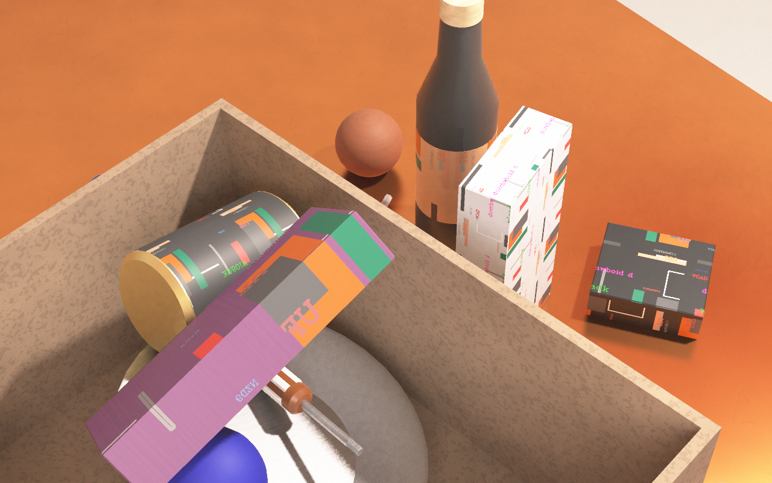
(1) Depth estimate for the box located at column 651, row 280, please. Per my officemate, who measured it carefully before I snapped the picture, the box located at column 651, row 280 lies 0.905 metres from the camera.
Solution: 0.905 metres
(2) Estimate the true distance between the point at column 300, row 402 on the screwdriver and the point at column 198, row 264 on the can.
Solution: approximately 0.112 metres
